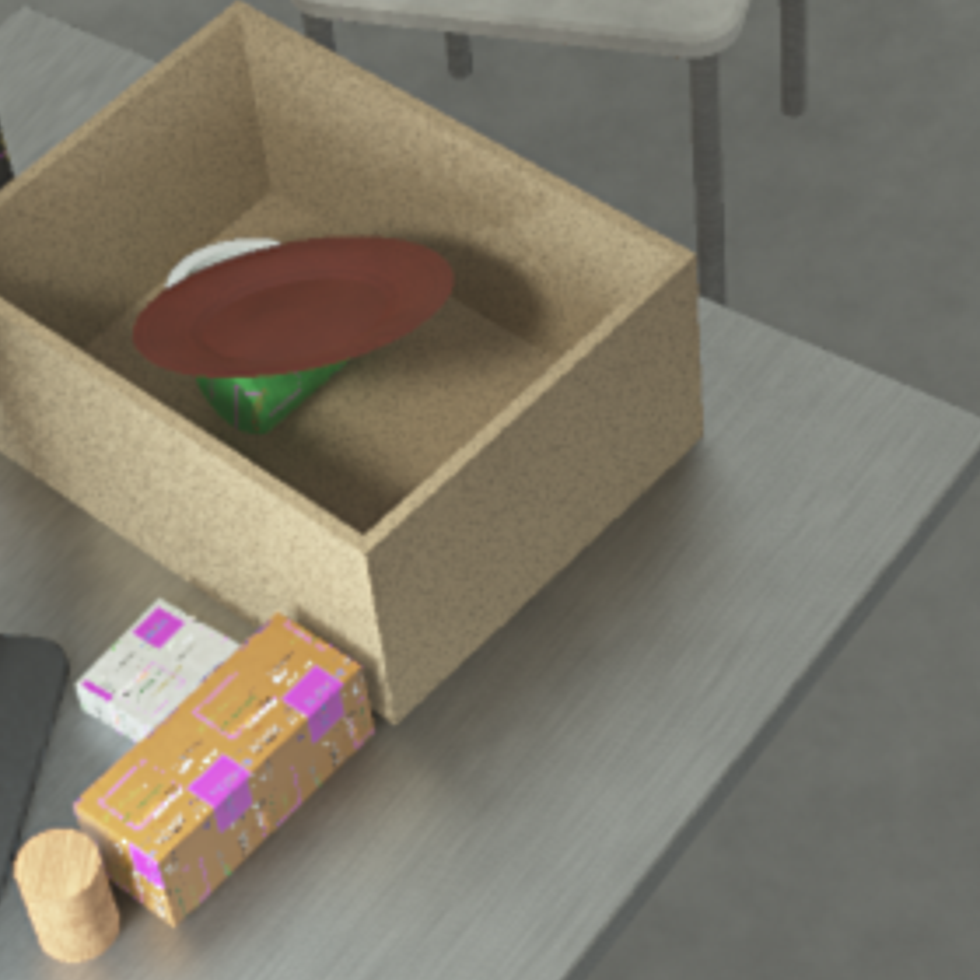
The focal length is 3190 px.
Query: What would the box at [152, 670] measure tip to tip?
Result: 0.09 meters
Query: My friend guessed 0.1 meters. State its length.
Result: 0.09 meters
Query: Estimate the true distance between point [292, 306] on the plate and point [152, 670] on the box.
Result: 0.25 meters
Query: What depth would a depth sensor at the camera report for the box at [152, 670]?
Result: 2.02 meters
